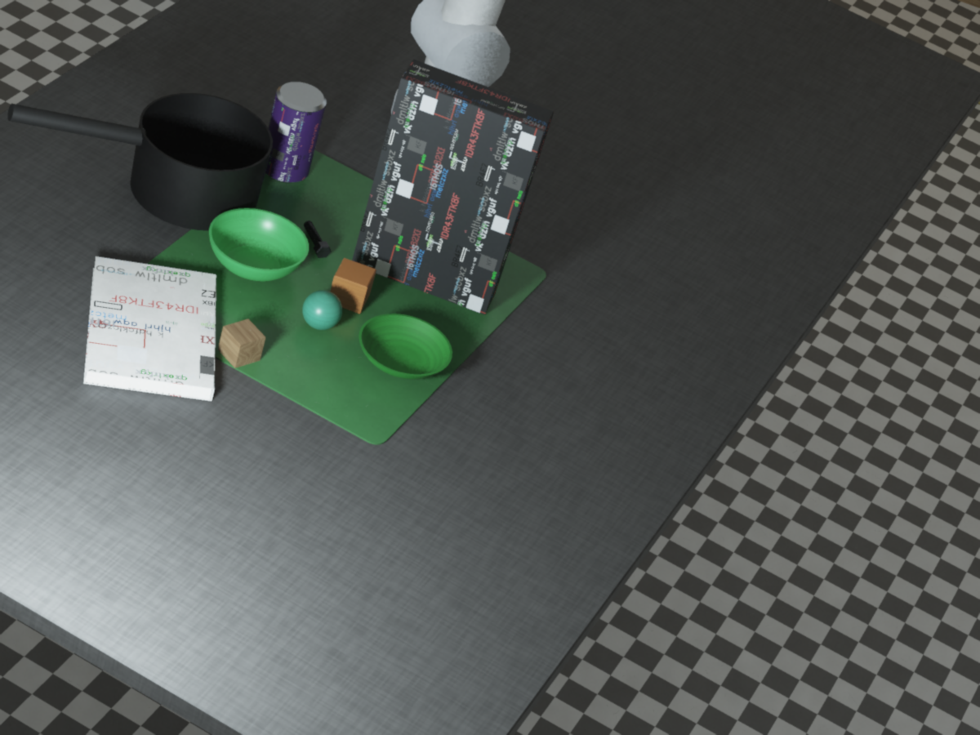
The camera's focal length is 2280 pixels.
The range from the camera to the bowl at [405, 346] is 2.81 metres.
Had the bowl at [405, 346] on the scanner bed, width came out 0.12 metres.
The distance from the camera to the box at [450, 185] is 2.92 metres.
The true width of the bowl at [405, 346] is 0.12 metres.
